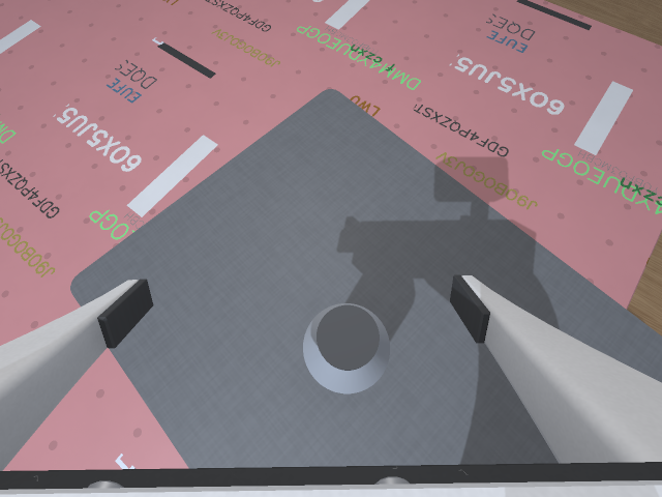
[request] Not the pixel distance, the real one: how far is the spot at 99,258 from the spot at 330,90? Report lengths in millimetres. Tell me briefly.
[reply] Estimated: 343 millimetres.
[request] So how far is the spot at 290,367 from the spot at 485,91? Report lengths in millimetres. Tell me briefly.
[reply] approx 415 millimetres
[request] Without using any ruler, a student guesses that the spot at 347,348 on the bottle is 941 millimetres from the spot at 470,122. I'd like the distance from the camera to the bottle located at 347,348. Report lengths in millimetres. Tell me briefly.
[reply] Roughly 156 millimetres.
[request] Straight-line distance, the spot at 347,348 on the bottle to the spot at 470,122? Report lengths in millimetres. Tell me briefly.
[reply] Somewhere around 370 millimetres.
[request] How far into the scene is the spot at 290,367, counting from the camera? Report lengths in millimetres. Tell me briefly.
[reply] About 315 millimetres from the camera.
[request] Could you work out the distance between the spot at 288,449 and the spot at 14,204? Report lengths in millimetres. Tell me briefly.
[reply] Roughly 418 millimetres in a straight line.
